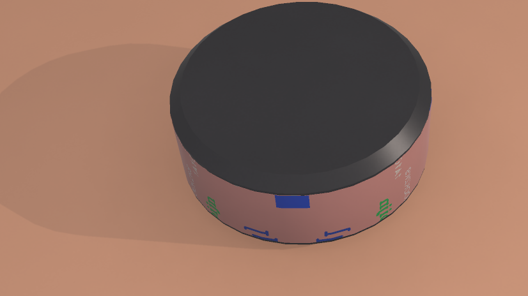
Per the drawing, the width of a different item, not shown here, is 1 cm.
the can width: 8 cm
